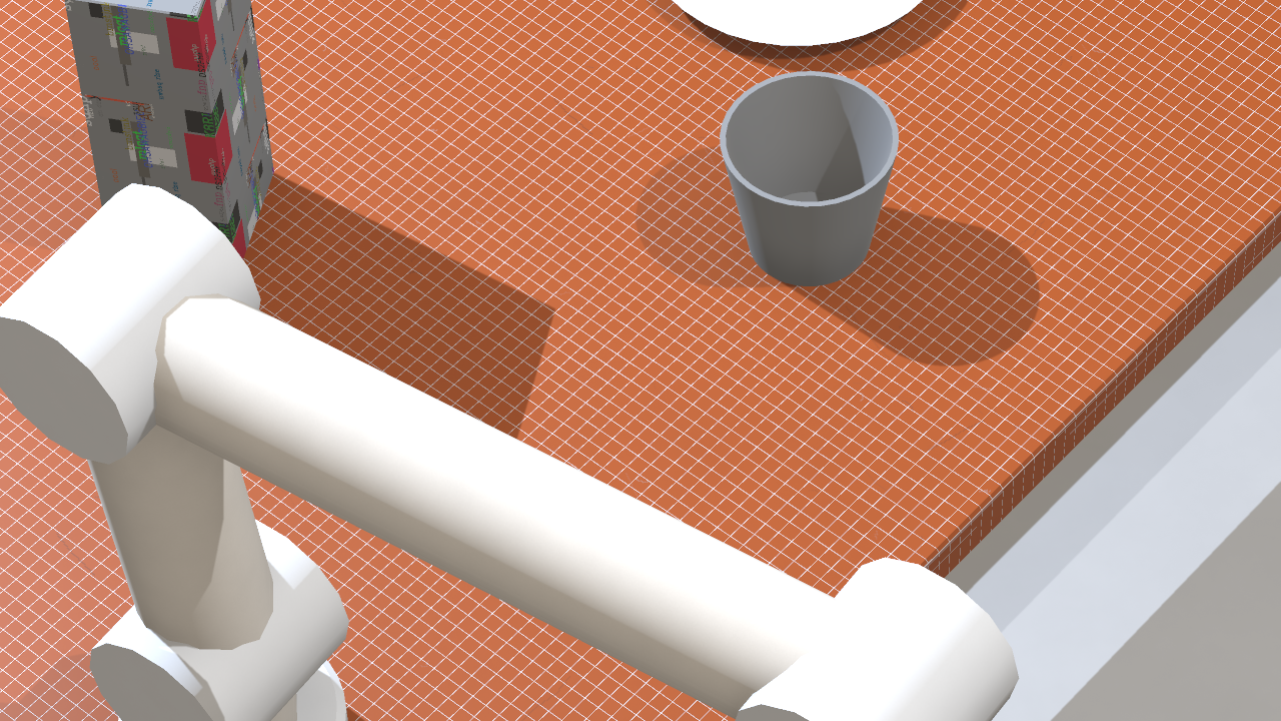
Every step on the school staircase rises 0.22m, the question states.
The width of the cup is 0.08m.
